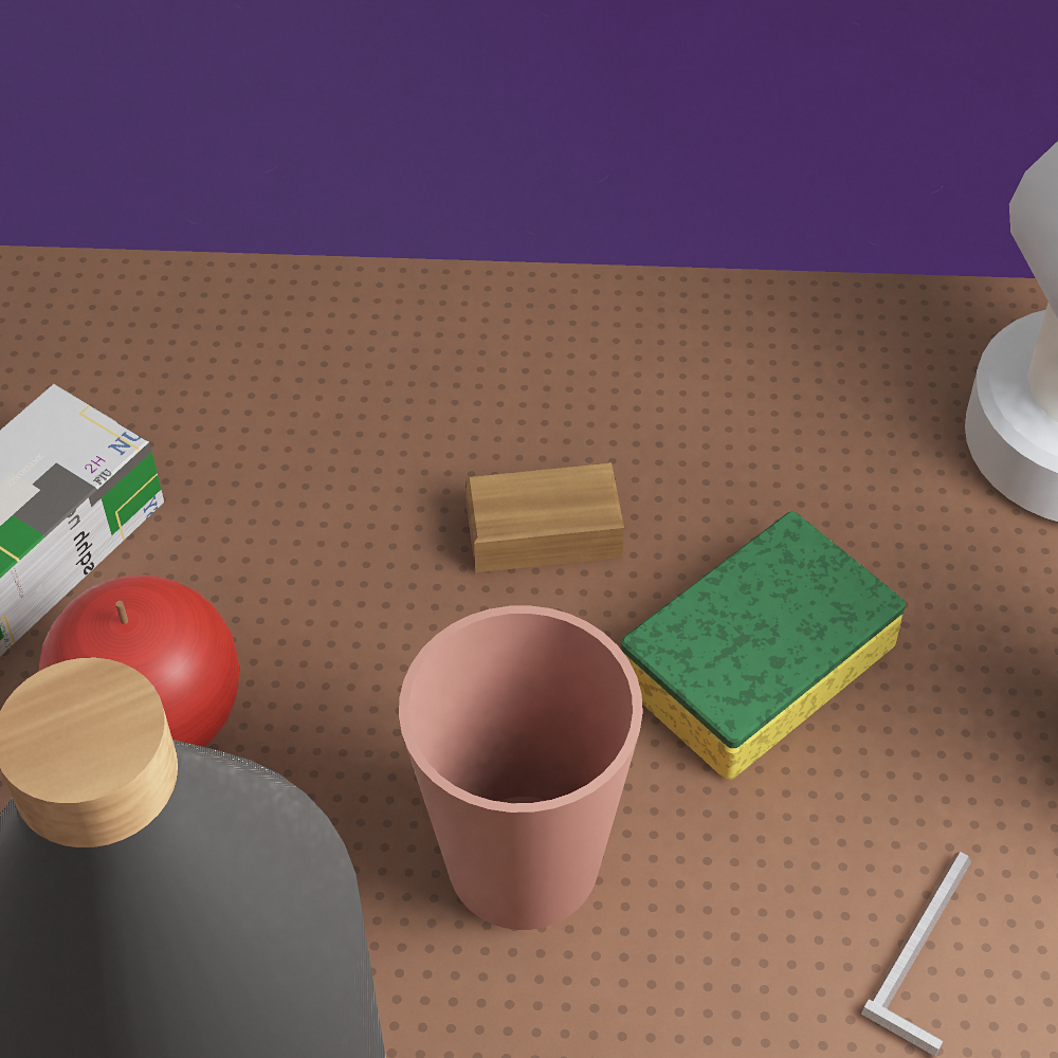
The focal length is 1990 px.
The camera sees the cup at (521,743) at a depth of 671 mm.
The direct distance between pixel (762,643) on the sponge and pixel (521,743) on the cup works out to 96 mm.
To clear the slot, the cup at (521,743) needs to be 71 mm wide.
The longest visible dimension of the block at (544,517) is 57 mm.
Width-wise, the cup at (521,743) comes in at 69 mm.
